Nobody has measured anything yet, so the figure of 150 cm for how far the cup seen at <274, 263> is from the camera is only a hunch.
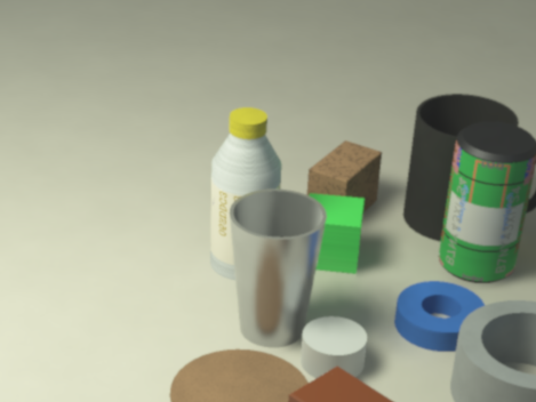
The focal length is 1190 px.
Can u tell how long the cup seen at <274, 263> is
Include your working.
Depth: about 92.2 cm
Endpoints: (252, 342), (283, 189)
Apparent size = sqrt((283 - 252)^2 + (342 - 189)^2) = 156 px
True size = depth * apparent size / focal length = 92.2 * 156 / 1190 = 12.1 cm
